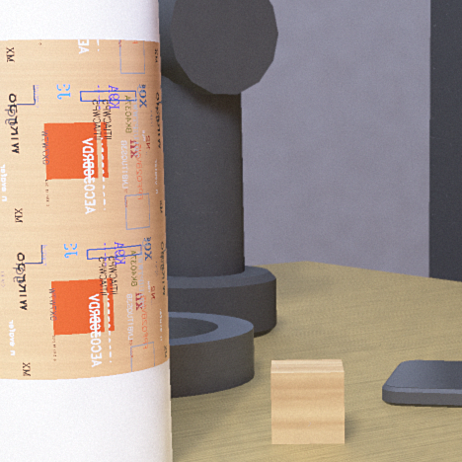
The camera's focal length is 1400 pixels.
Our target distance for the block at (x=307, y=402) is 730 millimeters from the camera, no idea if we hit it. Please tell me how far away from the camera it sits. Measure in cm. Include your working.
Actual size ~ 2.8 cm
Edges: (271, 401), (344, 401)
Apparent size = 344 - 271 = 73 px
Depth = focal length * actual size / apparent size = 1400 * 2.8 / 73 = 53.7 cm
